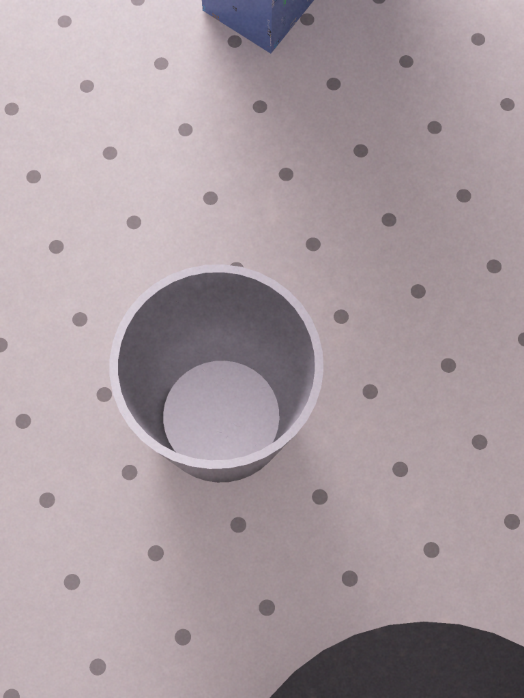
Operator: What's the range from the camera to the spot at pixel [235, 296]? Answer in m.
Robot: Around 0.498 m.
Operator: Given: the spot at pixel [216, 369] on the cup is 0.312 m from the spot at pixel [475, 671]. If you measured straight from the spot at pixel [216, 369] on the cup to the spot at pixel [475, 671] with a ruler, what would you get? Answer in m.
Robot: 0.312 m.
